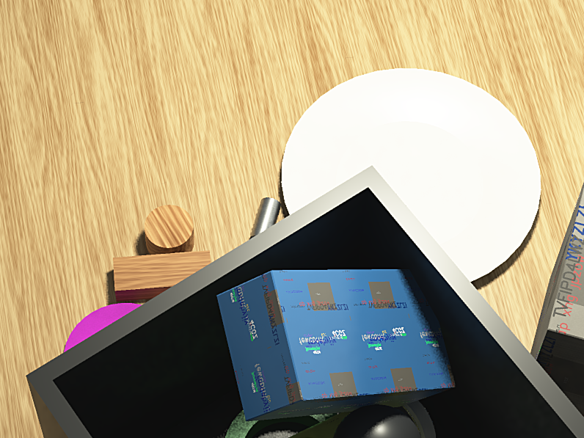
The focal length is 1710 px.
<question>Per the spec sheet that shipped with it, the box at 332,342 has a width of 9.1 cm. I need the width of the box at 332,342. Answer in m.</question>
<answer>0.091m.</answer>
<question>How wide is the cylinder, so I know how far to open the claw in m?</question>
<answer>0.036m.</answer>
